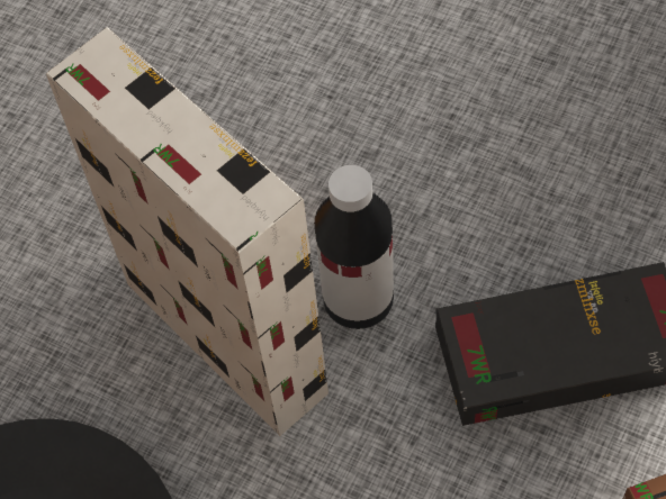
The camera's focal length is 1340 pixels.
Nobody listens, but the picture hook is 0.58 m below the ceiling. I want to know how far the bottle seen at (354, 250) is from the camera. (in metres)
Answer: 0.955 m
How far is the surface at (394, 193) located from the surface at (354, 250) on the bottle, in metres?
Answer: 0.176 m
